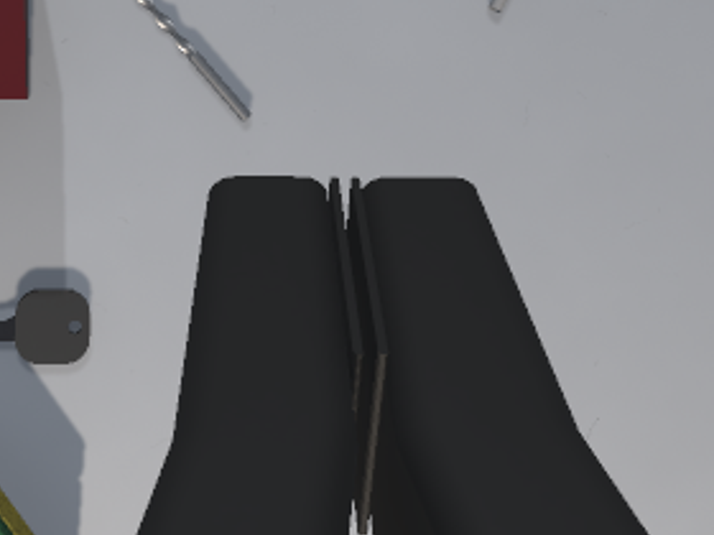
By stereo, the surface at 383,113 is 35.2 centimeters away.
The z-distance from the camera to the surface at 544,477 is 7.1 centimeters.
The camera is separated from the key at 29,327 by 33.1 centimeters.
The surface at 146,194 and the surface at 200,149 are 2 centimeters apart.
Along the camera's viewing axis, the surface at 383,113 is 35.2 centimeters out.
